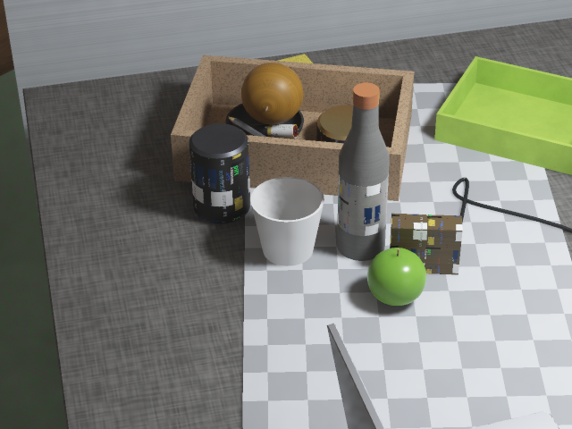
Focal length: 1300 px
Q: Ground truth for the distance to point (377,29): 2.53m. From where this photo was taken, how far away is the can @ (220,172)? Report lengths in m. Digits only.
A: 1.85
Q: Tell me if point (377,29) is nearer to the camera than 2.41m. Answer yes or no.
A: No
